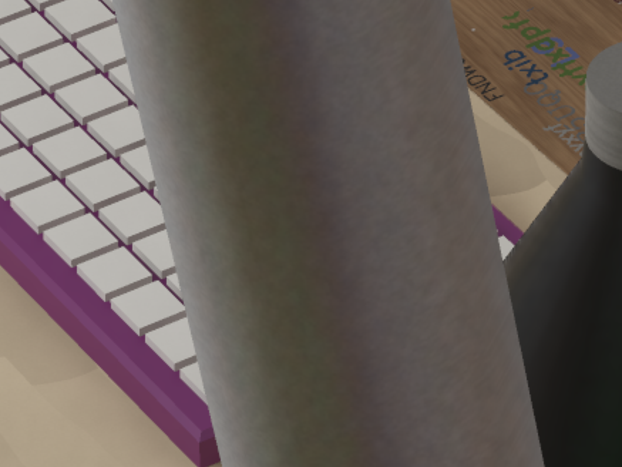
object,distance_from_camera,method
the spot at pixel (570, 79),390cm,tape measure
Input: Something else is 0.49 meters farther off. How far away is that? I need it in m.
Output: 4.39
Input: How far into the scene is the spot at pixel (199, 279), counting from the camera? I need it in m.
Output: 1.415
